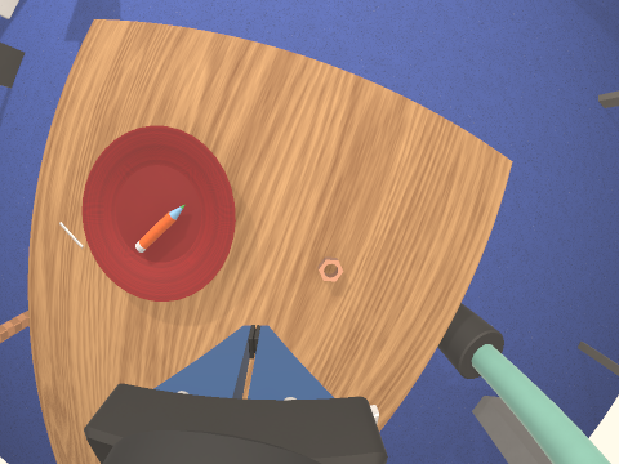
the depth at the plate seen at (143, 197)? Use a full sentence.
The z-distance from the camera to the plate seen at (143, 197) is 12.4 inches.
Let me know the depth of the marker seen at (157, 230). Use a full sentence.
Measured from the camera, the marker seen at (157, 230) is 12.2 inches away.
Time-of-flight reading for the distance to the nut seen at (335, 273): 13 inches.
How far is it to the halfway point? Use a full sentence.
It works out to 6.5 inches.
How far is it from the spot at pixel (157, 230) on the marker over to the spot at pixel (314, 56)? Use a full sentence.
From the spot at pixel (157, 230) on the marker to the spot at pixel (314, 56) it is 36.5 inches.
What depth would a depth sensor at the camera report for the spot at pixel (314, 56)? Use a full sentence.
The spot at pixel (314, 56) is at a depth of 36.8 inches.
